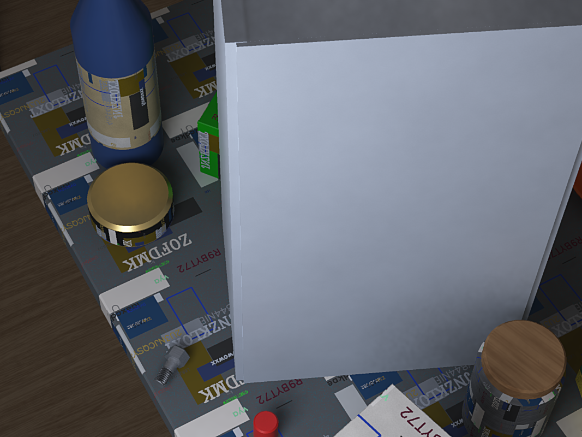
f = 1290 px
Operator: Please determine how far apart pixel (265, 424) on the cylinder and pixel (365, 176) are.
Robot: 300 millimetres
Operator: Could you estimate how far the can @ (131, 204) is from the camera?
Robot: 1268 millimetres
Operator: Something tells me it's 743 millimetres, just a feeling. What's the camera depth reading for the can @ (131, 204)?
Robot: 1268 millimetres
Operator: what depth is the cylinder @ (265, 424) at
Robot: 1142 millimetres
